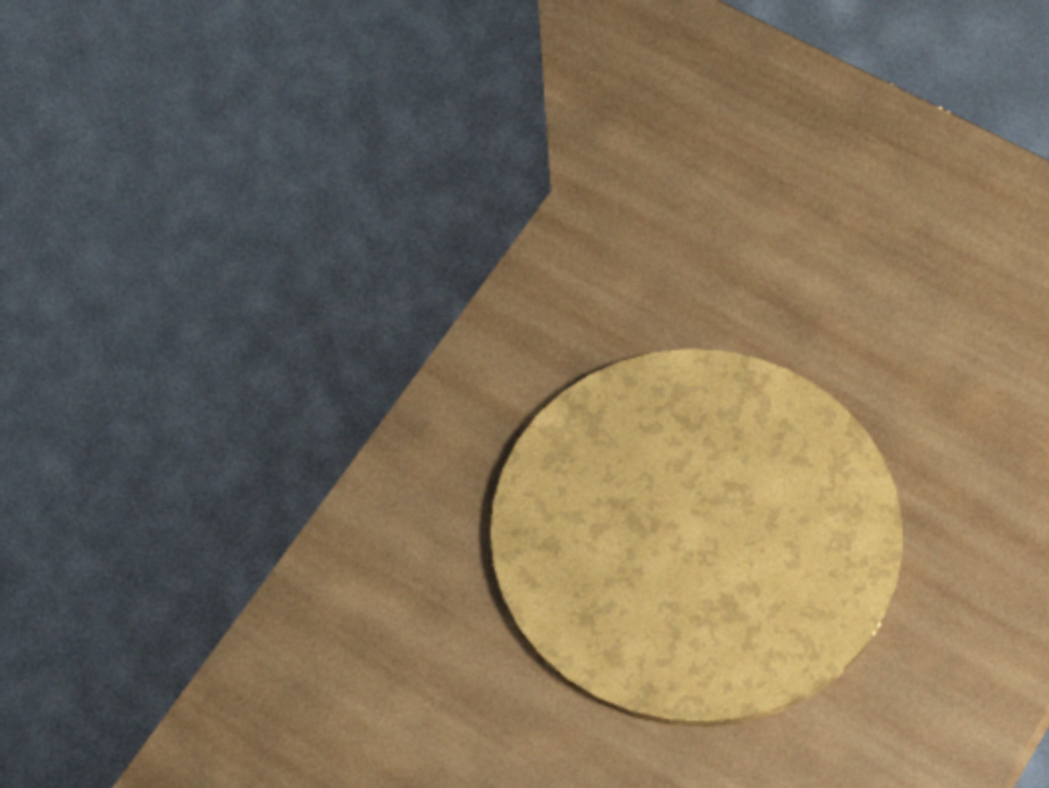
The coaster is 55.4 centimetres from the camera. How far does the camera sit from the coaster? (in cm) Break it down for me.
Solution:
Distance from the camera = 55.4 cm (given)
No estimate is needed, so the answer is 55.4 cm.
